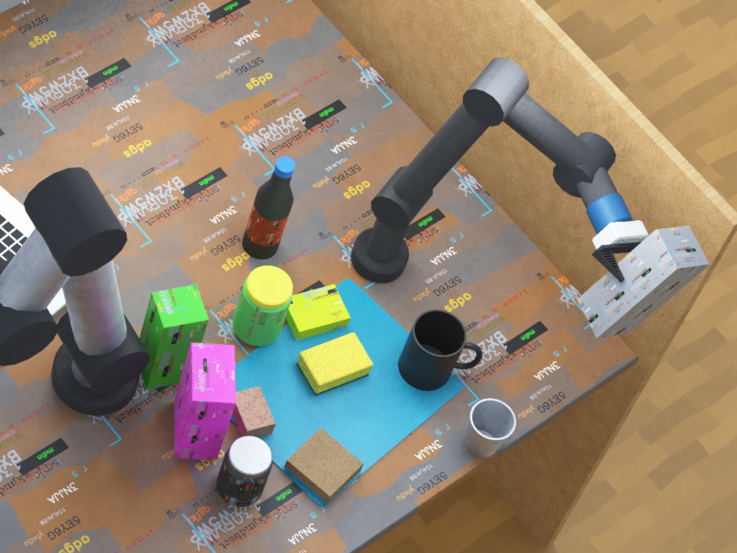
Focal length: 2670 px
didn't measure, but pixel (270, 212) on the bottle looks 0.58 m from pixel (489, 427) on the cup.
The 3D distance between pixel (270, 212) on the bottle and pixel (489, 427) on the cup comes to 0.49 m.
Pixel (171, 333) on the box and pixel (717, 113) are 1.99 m apart.
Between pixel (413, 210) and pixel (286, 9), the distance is 0.6 m.
